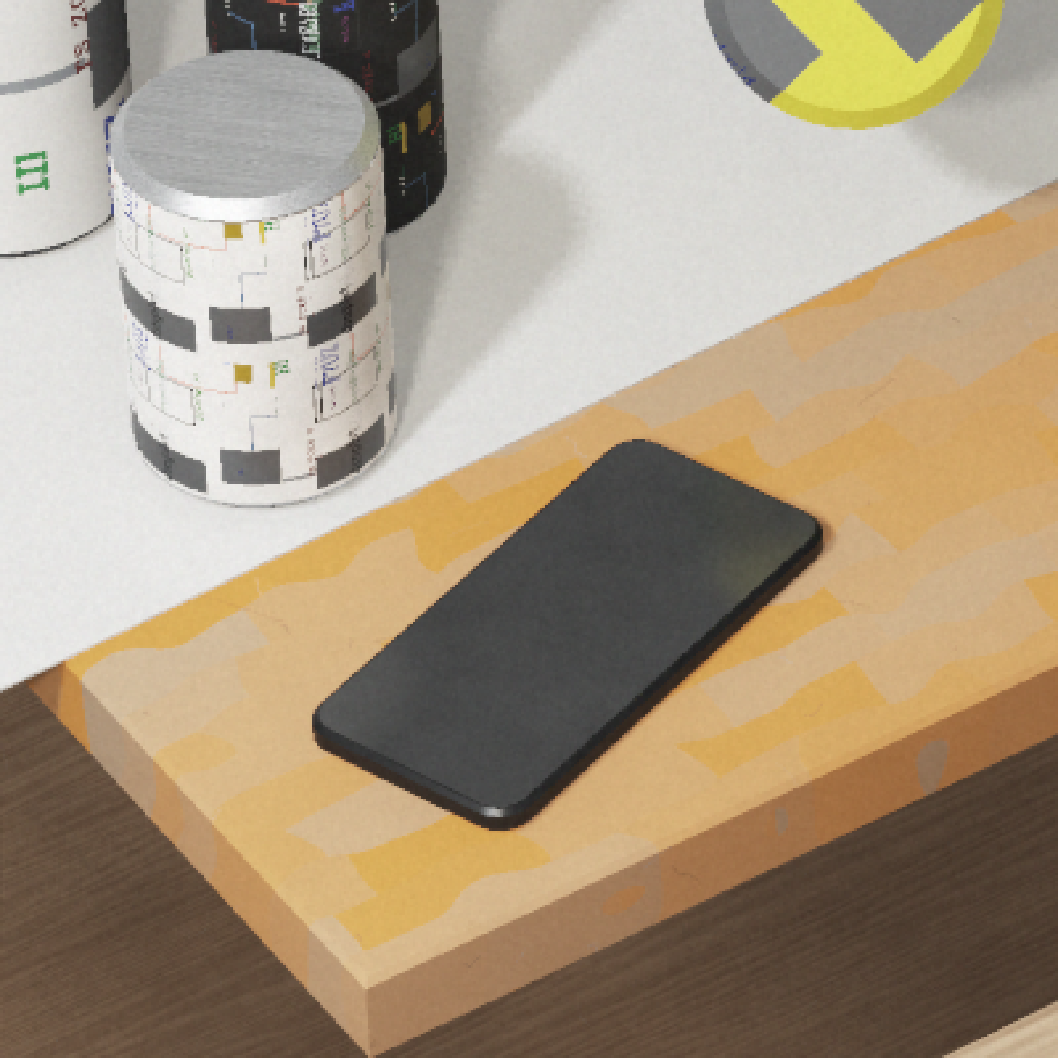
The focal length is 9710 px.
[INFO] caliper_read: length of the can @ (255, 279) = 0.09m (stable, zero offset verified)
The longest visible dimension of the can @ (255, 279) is 0.09m.
